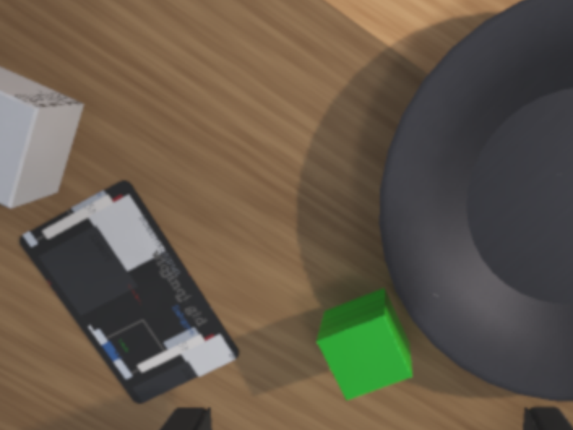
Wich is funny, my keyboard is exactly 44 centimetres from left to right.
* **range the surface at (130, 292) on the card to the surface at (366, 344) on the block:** 10.1 centimetres
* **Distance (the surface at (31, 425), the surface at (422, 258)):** 19.2 centimetres
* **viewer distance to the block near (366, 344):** 19.1 centimetres
